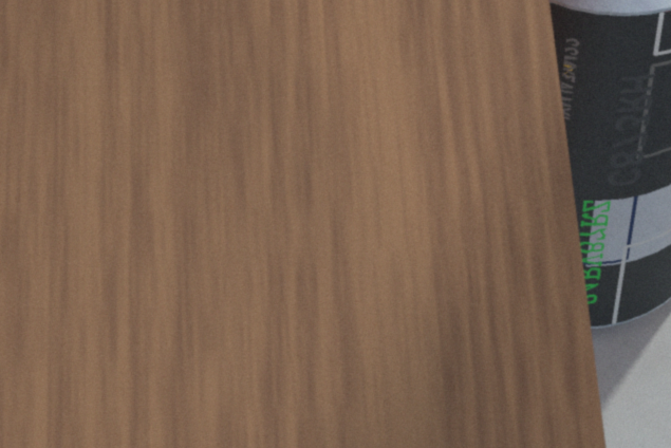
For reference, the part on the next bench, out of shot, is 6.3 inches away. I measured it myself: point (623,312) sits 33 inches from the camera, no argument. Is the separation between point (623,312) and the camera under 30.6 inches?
No

